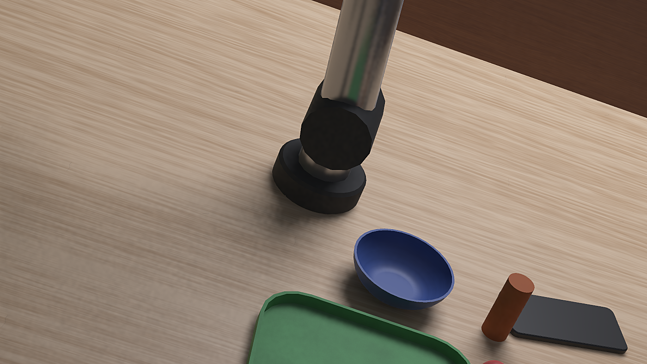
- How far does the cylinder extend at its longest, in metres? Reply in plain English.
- I'd say 0.09 m.
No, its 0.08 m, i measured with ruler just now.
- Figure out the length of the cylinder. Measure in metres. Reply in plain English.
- 0.08 m.
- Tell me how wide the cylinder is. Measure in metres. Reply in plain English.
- 0.03 m
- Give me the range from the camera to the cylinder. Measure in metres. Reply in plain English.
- The depth is 1.53 m.
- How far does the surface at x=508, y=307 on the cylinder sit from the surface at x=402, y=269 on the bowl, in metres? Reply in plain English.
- It comes to 0.13 m.
